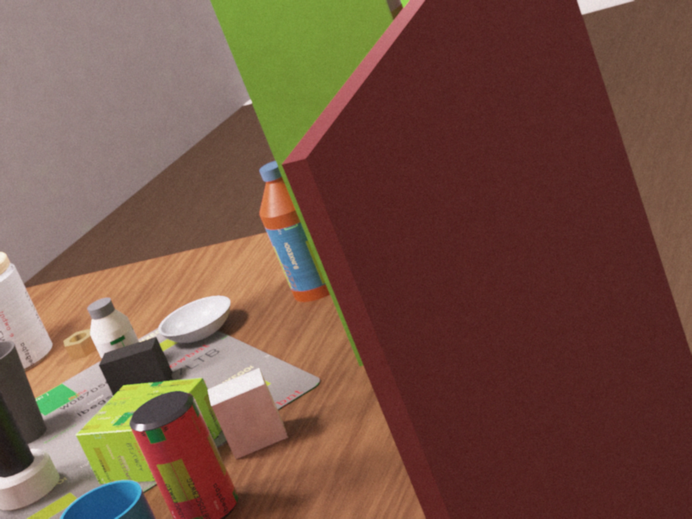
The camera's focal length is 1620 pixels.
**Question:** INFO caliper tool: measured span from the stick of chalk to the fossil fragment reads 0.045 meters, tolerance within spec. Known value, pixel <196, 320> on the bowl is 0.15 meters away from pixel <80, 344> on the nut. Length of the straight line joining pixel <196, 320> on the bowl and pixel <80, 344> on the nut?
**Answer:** 0.15 meters

